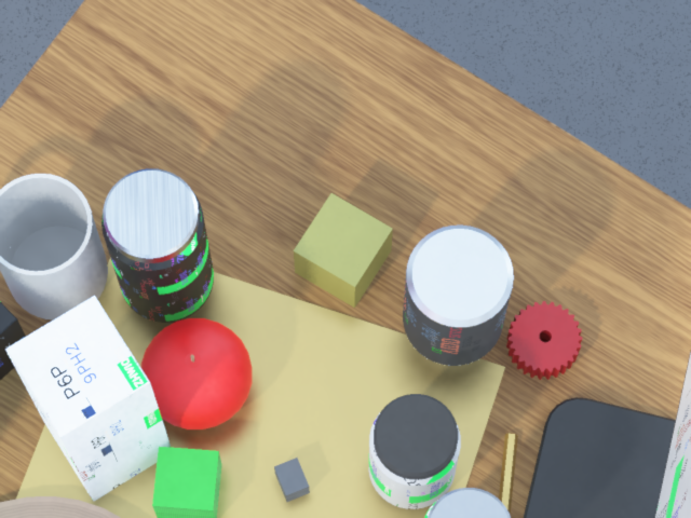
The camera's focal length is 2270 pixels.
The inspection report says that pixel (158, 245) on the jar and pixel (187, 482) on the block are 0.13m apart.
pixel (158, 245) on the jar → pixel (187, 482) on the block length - 0.13m
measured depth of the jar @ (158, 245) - 1.12m
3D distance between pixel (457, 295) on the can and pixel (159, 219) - 0.15m
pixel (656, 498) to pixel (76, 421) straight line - 0.32m
